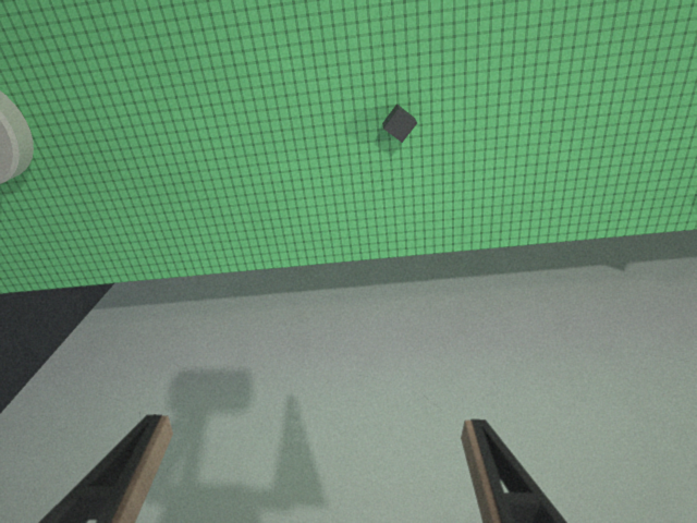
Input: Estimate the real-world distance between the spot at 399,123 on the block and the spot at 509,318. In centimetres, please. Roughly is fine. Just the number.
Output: 28
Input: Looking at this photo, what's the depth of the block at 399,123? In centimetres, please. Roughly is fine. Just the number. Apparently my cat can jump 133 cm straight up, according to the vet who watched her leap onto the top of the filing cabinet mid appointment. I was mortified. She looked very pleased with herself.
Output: 34
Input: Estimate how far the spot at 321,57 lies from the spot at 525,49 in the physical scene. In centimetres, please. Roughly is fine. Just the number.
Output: 16
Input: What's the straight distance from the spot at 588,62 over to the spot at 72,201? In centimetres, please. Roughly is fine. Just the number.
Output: 46
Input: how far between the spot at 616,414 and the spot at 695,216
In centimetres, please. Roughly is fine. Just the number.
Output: 20
